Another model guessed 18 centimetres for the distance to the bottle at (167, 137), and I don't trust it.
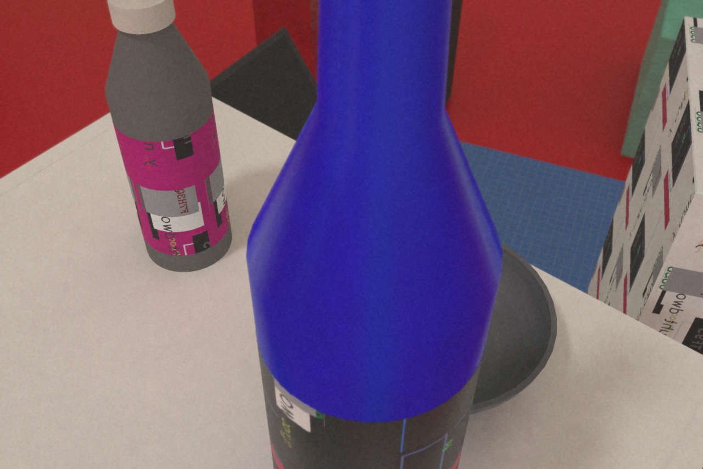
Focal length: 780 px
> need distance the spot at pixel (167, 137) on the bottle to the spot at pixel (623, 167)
195.1 centimetres
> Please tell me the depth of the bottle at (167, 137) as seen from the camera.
39.7 centimetres
